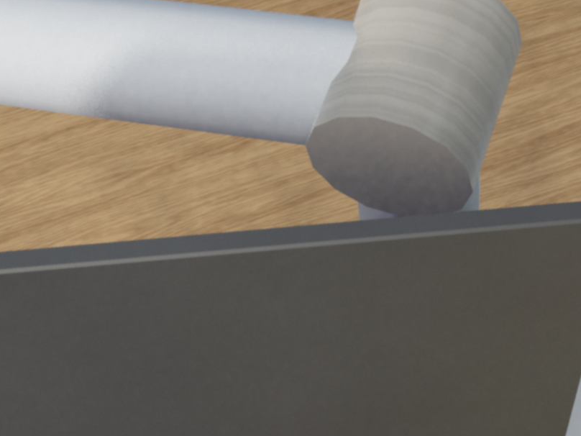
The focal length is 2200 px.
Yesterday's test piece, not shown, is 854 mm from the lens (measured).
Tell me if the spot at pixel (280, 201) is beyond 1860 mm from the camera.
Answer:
Yes
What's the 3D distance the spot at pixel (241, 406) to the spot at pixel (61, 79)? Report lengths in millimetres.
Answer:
171 mm
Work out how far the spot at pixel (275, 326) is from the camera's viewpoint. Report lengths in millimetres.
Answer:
737 mm
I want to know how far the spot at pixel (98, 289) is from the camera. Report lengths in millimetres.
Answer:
702 mm
